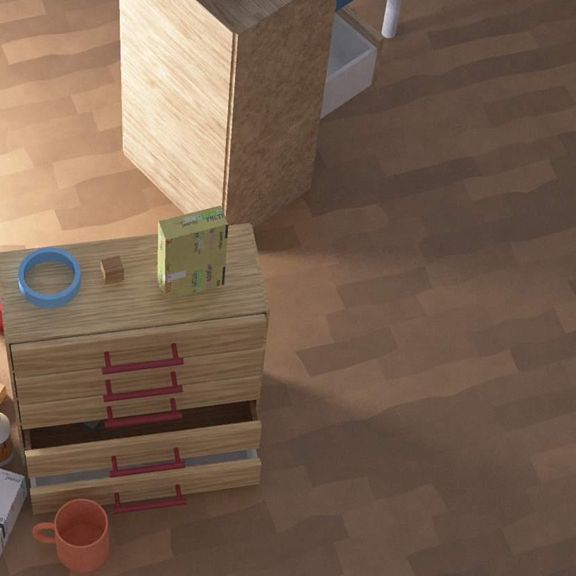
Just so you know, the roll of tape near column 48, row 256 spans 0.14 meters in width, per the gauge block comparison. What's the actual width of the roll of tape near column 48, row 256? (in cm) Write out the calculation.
True size ≈ 14.0 cm (from the question)
So the width is 14.0 cm.
